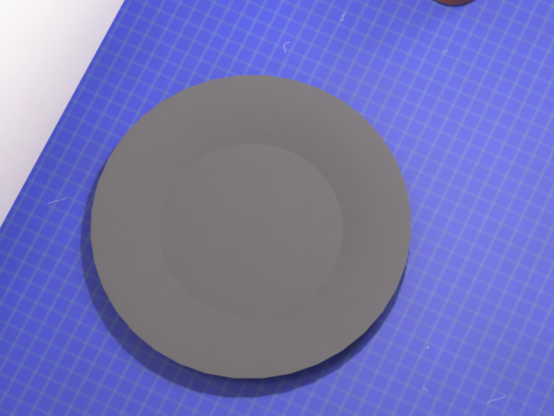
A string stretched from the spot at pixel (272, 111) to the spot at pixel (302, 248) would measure 0.1m.
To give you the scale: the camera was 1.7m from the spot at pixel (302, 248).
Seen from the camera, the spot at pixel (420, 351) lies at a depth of 1.7m.
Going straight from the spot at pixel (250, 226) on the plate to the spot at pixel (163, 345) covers 0.1m.
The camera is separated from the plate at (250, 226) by 1.7m.
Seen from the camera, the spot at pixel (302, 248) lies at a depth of 1.7m.
